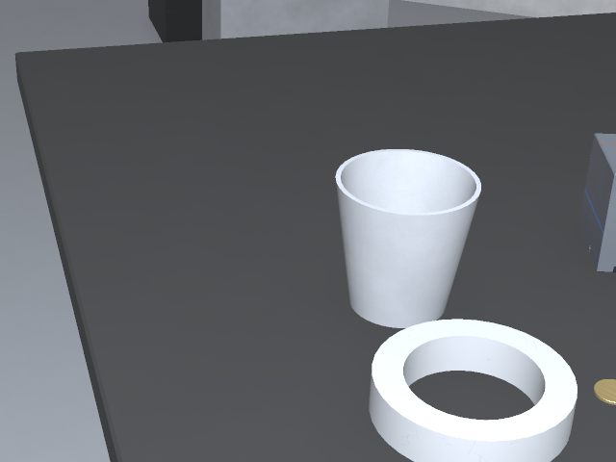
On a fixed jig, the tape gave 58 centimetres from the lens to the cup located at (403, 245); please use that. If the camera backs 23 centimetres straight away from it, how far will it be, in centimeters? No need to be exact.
81 centimetres.
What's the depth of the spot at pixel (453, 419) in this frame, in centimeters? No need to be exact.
52 centimetres.
